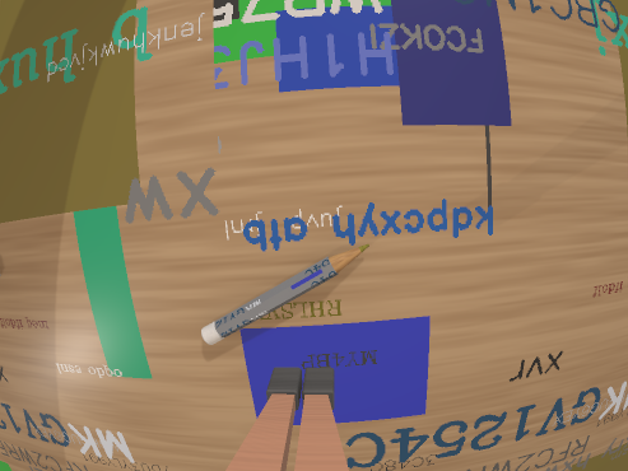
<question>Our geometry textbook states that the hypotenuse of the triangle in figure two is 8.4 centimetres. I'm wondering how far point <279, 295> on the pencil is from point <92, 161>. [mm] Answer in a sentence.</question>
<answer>The 3D distance between point <279, 295> on the pencil and point <92, 161> comes to 111 millimetres.</answer>
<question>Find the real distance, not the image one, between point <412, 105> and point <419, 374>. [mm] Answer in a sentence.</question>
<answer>The Euclidean distance from point <412, 105> to point <419, 374> measures 127 millimetres.</answer>
